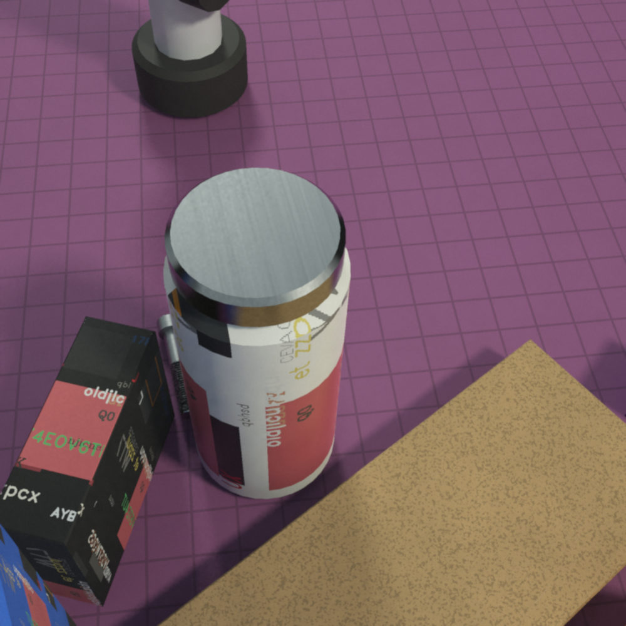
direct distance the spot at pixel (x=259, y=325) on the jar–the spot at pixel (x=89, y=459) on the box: 0.09 m.
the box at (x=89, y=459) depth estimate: 0.31 m.
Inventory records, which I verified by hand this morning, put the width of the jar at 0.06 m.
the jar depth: 0.27 m.
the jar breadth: 0.06 m.
